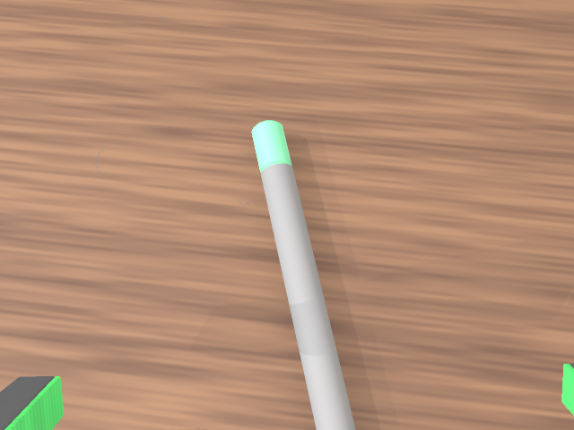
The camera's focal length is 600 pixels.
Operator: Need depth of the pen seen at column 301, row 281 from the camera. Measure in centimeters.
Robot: 15.4 centimeters
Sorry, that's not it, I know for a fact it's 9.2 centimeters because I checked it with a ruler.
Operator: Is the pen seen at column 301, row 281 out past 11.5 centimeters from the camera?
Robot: no
